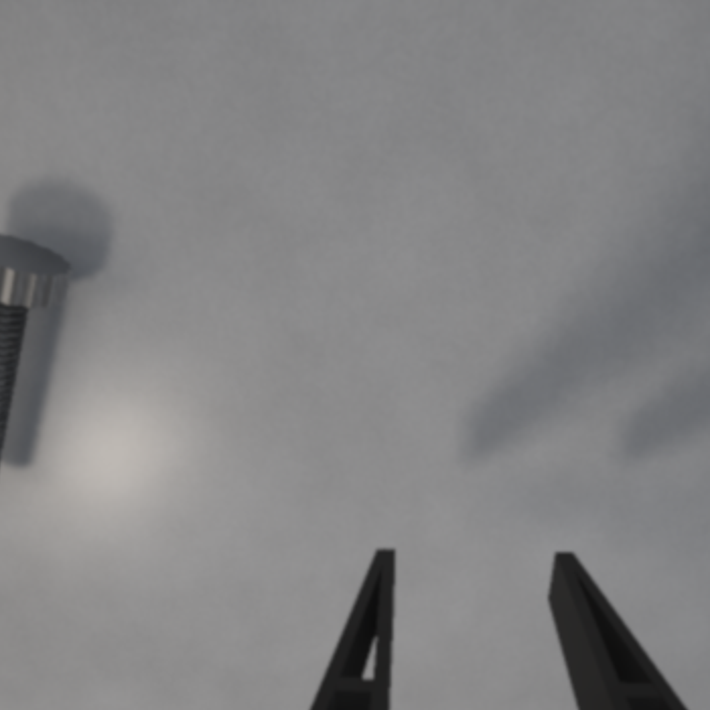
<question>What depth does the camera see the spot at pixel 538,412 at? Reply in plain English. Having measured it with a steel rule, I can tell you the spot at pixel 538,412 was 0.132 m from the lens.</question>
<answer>Relative to the camera, the spot at pixel 538,412 sits at a depth of 0.132 m.</answer>
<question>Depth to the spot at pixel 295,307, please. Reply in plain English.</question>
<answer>The camera is separated from the spot at pixel 295,307 by 0.129 m.</answer>
